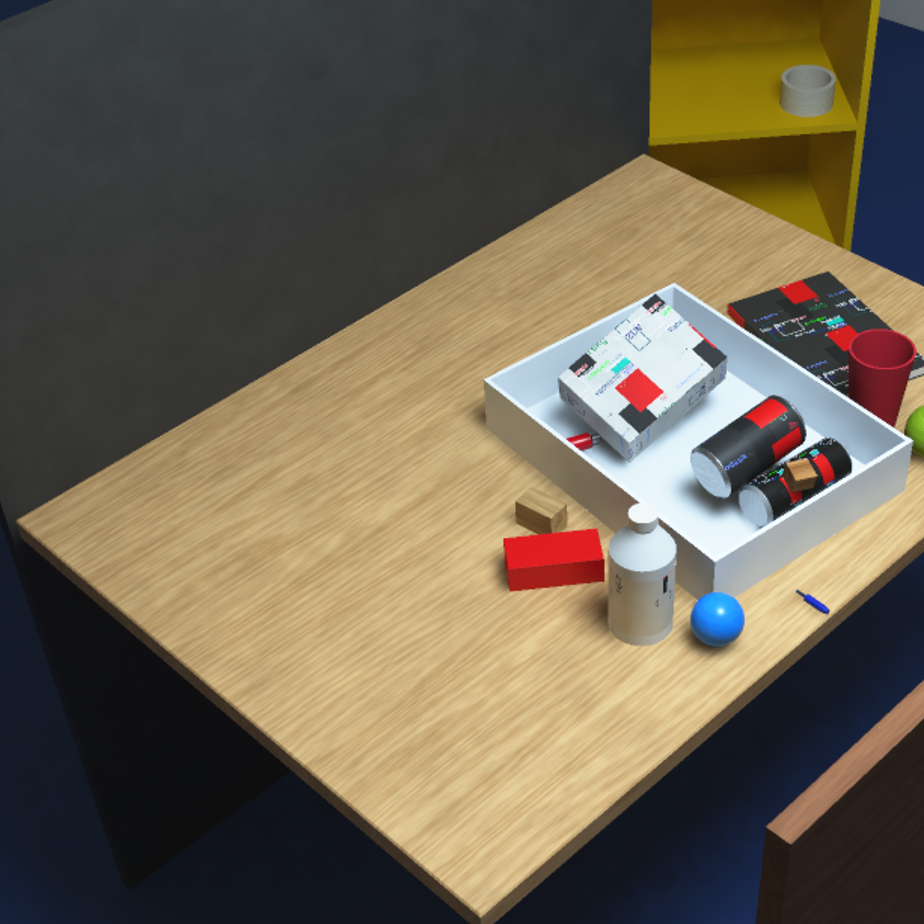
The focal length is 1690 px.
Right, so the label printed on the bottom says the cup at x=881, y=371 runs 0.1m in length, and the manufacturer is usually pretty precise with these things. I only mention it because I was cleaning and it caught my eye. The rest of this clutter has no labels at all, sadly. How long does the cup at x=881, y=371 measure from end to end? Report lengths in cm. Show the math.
Actual size ≈ 10.0 cm (as stated)
Answer: 10.0 cm
